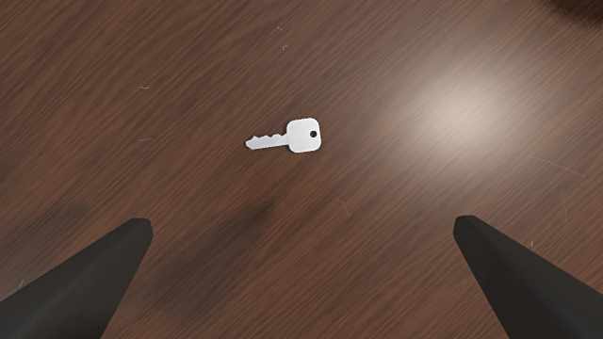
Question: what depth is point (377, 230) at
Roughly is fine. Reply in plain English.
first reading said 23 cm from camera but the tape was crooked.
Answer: The depth of point (377, 230) is 21 cm.

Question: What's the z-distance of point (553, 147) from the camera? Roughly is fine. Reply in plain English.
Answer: In camera coordinates, point (553, 147) has a depth of 21 cm.

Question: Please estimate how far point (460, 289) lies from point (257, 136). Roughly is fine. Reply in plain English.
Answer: Going straight from point (460, 289) to point (257, 136) covers 15 cm.

